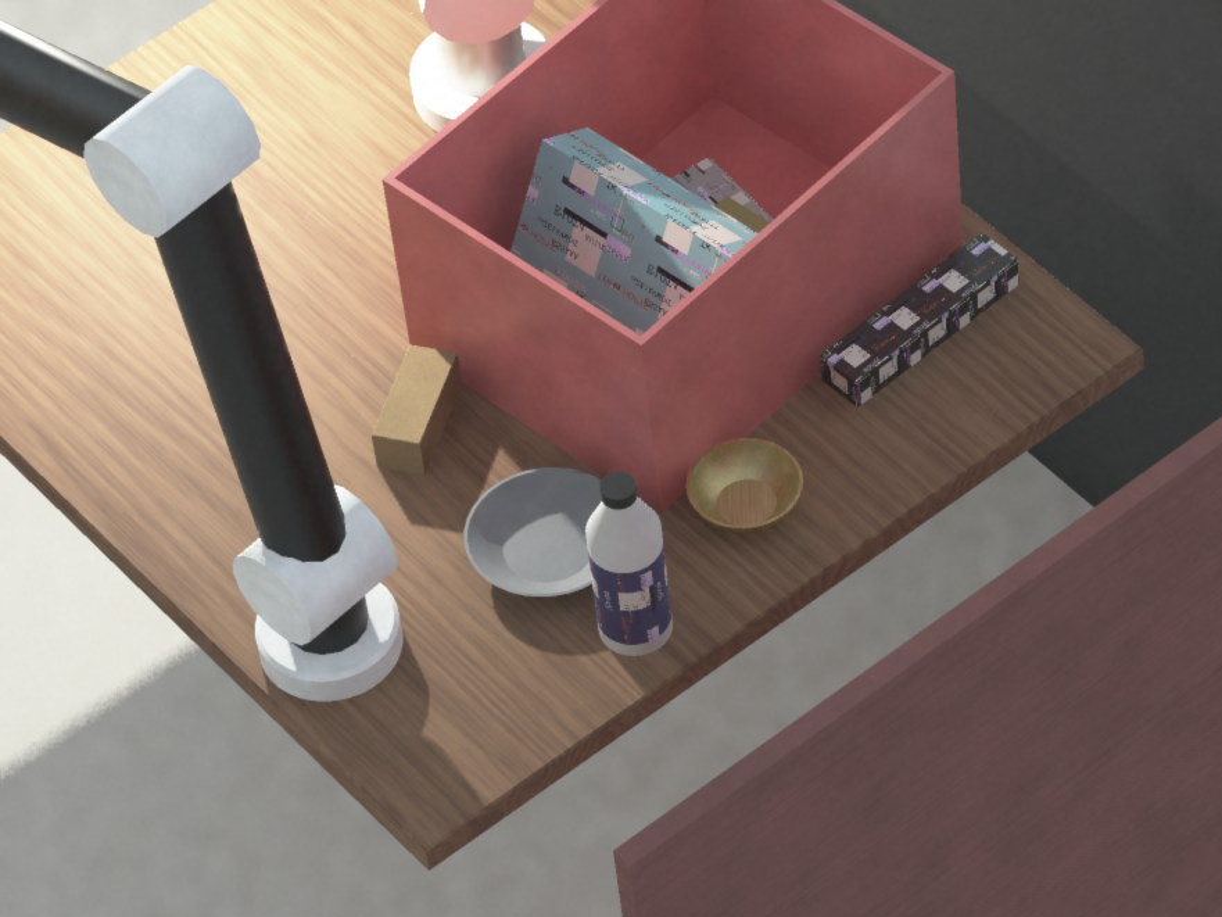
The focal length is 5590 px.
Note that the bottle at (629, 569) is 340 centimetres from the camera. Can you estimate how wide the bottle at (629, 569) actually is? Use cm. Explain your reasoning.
Depth = 340.0 cm, as given
Opposite edges: (591, 568), (664, 559)
Span in the image = sqrt((664 - 591)**2 + (568 - 559)**2) = 74 px
Physical span = depth * span in the image / focal length = 340.0 * 74 / 5590 = 4.5 cm
